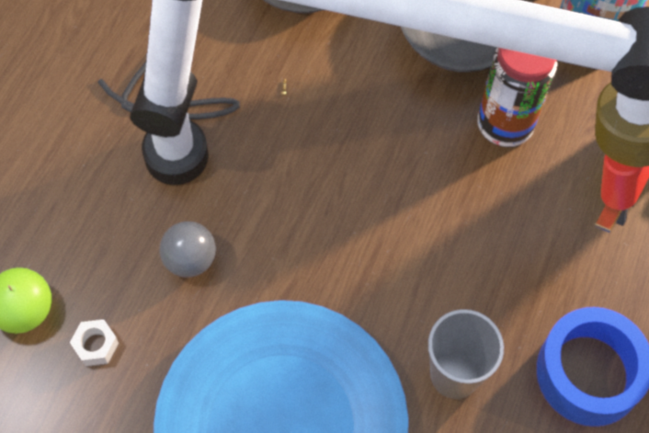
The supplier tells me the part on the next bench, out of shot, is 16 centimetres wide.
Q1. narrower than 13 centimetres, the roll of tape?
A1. yes

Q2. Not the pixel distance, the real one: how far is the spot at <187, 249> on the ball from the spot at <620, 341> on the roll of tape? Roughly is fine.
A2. Around 44 centimetres, point to point.

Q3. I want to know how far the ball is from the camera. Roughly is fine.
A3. Estimated at 114 centimetres.

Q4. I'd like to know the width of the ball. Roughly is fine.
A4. Somewhere near 6 centimetres.

